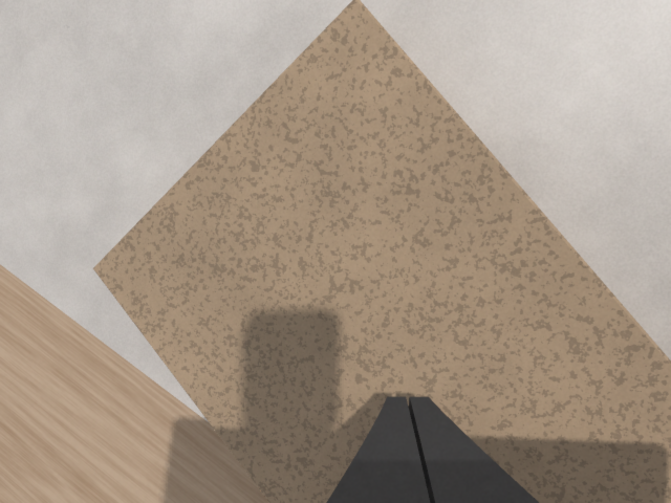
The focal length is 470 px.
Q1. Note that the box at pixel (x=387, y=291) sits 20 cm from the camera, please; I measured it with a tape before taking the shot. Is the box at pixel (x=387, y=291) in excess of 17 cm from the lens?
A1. yep

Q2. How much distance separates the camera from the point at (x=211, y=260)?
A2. about 22 cm

